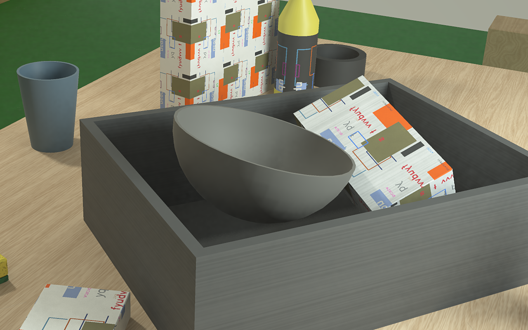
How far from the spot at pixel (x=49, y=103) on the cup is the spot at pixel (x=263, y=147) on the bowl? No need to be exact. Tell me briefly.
approx 31 cm
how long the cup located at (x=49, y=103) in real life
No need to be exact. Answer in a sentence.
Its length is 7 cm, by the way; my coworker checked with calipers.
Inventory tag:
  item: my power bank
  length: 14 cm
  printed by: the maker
It's 7 cm long.
